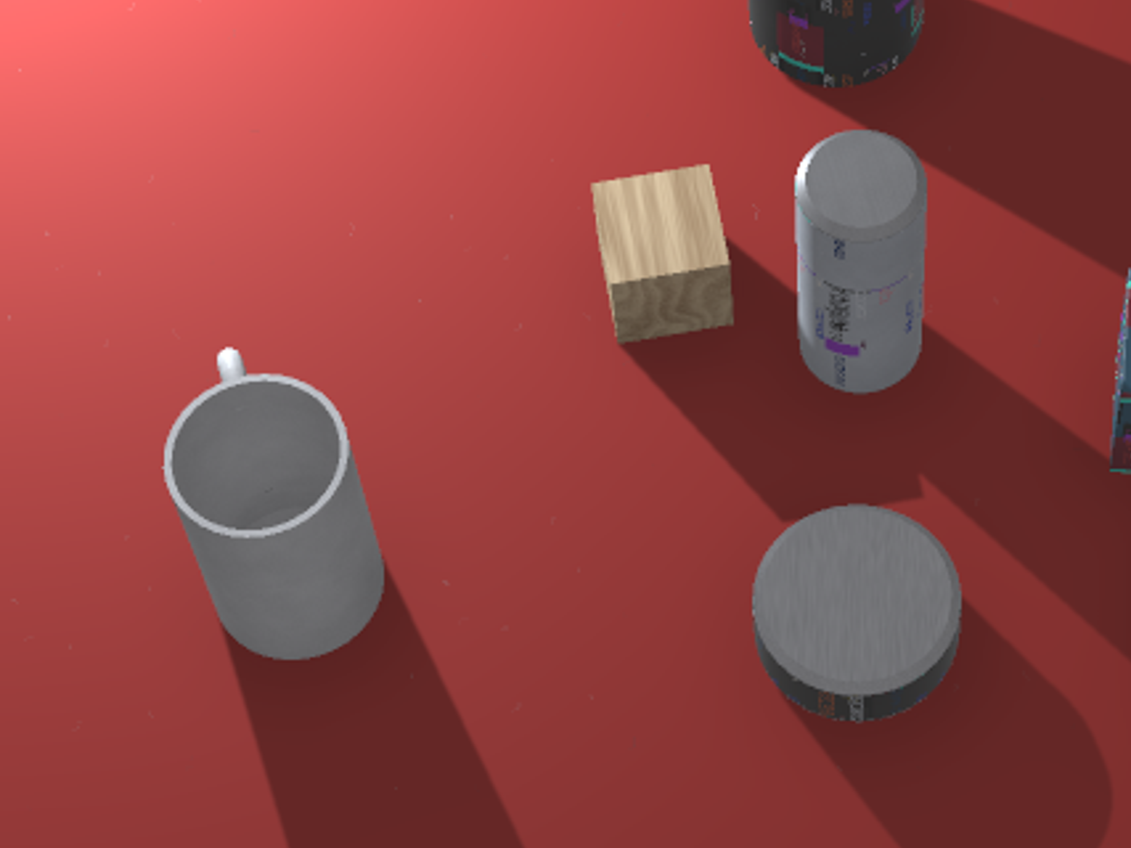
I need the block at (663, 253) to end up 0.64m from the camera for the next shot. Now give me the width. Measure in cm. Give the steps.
Distance from the camera: about 139.8 cm
Opposite edges: (605, 263), (725, 243)
Apparent size = sqrt((725 - 605)^2 + (263 - 243)^2) = 122 px
Focal length: about 3290 px
True size = distance from the camera * apparent size / focal length = 139.8 * 122 / 3290 = 5.2 cm
